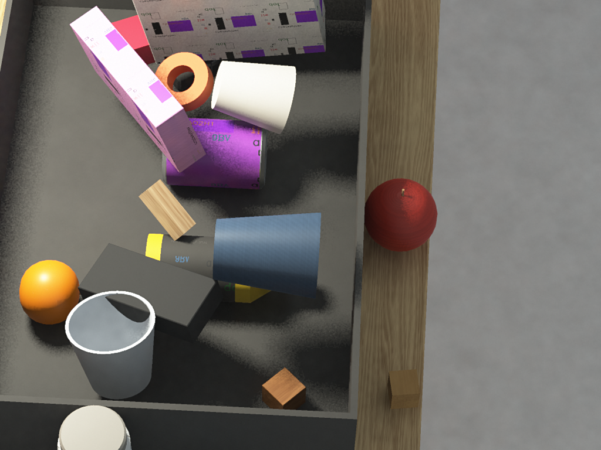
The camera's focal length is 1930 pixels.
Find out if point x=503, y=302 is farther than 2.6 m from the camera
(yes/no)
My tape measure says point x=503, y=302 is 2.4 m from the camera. no
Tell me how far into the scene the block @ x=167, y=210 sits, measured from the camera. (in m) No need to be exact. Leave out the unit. 1.6
